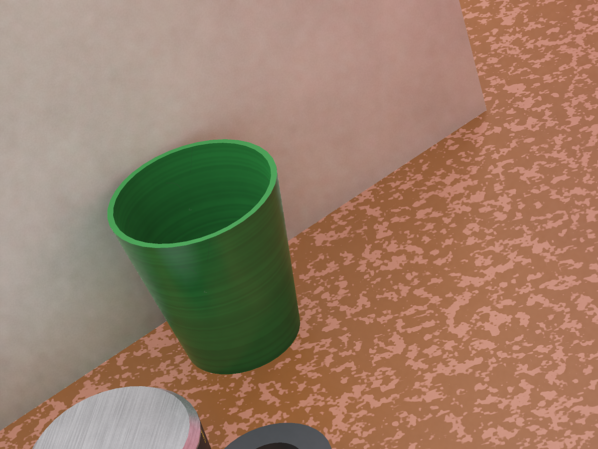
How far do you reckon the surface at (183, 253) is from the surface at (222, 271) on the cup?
The distance from the surface at (222, 271) on the cup to the surface at (183, 253) is 2 centimetres.
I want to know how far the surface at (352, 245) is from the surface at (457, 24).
The segment joining the surface at (352, 245) and the surface at (457, 24) has a length of 14 centimetres.
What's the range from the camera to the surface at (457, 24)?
The depth of the surface at (457, 24) is 113 centimetres.
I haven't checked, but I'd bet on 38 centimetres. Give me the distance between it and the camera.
The surface at (457, 24) sits 113 centimetres from the camera.
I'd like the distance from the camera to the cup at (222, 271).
The range from the camera to the cup at (222, 271) is 99 centimetres.
